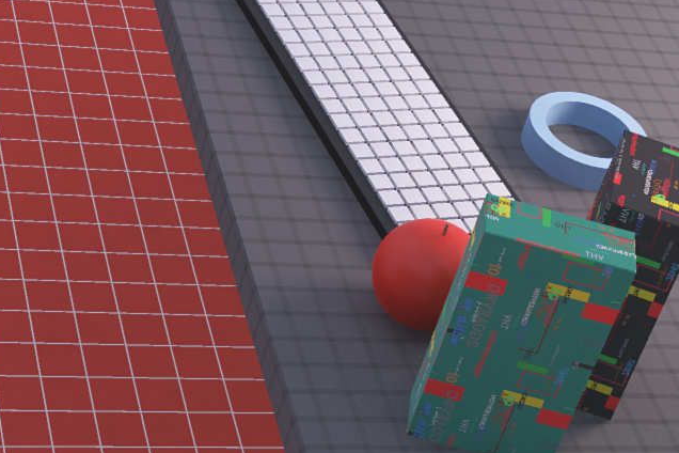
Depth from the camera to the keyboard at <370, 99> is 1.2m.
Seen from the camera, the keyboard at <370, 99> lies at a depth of 1.2m.
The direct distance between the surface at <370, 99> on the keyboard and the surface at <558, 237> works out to 0.29m.
